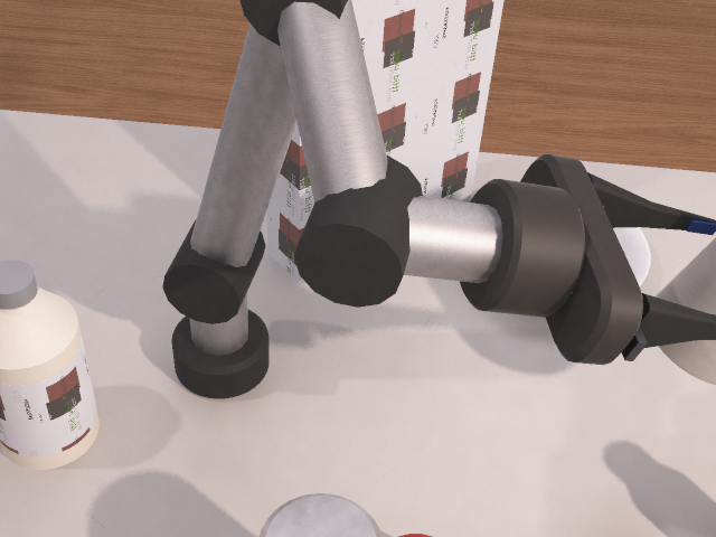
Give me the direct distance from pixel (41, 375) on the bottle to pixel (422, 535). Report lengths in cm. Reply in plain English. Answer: I get 25.5 cm.
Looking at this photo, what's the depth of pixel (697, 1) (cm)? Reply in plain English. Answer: The camera is 301.9 cm from pixel (697, 1).
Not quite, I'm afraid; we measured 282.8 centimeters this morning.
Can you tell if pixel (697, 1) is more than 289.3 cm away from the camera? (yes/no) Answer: No
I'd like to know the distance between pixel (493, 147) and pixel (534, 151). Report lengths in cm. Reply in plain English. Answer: Straight line: 9.3 cm.
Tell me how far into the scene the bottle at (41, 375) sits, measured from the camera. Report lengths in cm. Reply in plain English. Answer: The camera is 57.3 cm from the bottle at (41, 375).
